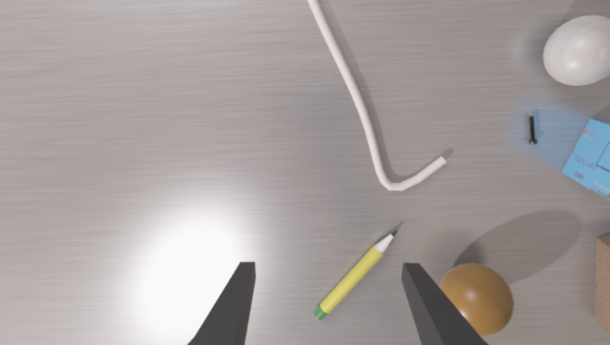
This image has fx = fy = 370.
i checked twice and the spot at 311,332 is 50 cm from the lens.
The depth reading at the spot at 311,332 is 50 cm.
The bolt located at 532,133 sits 38.3 cm from the camera.
